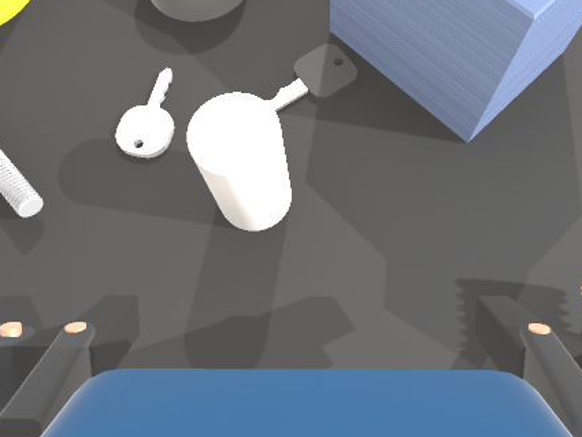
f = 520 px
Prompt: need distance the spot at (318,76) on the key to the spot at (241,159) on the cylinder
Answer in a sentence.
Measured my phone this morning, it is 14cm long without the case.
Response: Measured in 3D, the distance from the spot at (318,76) on the key to the spot at (241,159) on the cylinder is 8.2cm.

